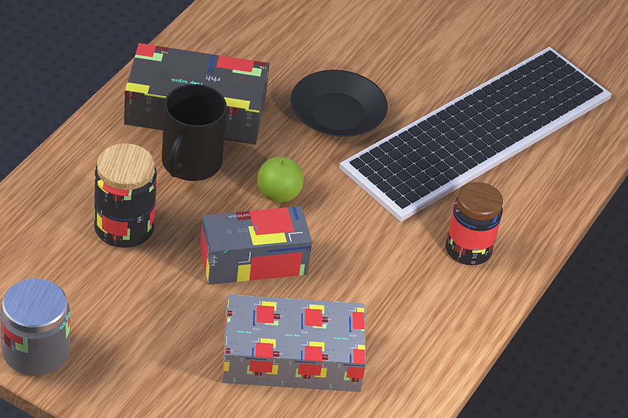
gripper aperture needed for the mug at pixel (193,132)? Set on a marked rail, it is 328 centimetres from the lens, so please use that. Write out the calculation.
Depth ≈ 328.0 cm (your figure)
Opposite edges: (163, 130), (224, 134)
Apparent size = √((224 - 163)² + (134 - 130)²) = 61 px
Focal length ≈ 1780 px
True size = depth · apparent size / focal length = 328.0 · 61 / 1780 = 11.2 cm
